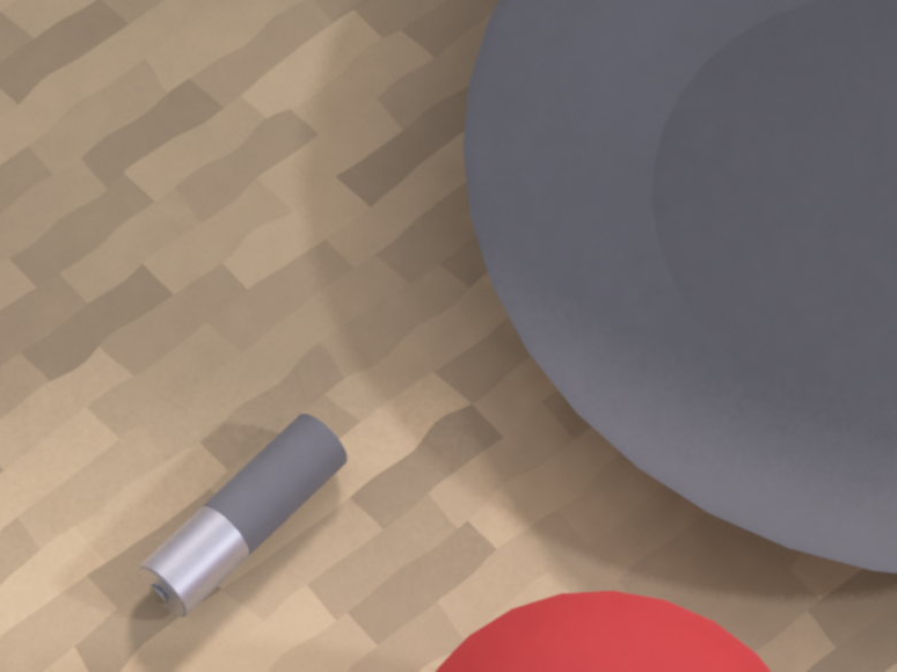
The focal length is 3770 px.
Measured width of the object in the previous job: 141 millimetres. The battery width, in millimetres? 14 millimetres.
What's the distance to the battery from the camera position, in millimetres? 787 millimetres.
